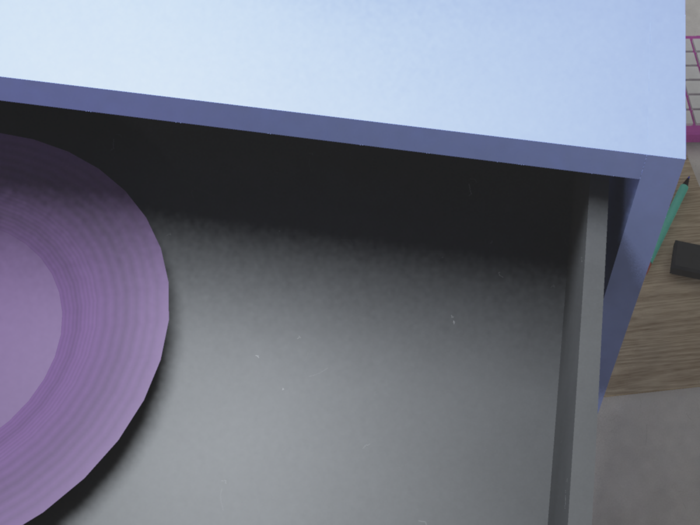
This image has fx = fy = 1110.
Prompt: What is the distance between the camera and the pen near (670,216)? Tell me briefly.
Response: Approximately 95 cm.

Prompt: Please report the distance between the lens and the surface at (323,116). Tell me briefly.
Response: About 44.7 cm from the camera.

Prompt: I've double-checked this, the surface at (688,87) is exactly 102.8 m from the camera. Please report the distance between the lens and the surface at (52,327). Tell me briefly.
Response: 50.2 cm or so.

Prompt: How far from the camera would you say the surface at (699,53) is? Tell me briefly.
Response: Around 105.5 cm.

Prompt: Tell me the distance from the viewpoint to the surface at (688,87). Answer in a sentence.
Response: 102.8 m can't be right. It looks like about 102.8 cm.

